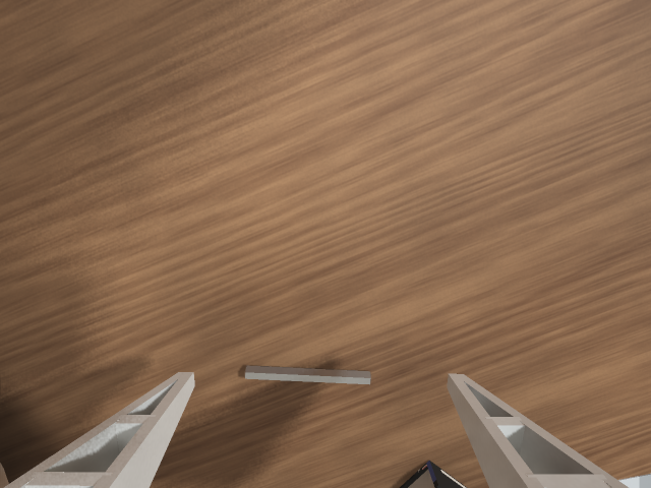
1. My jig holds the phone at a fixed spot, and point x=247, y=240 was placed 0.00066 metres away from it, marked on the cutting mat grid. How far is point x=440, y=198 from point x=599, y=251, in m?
0.064 metres
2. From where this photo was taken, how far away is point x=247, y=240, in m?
That 0.00066 metres doesn't fit this picture. I'd estimate 0.135 metres.
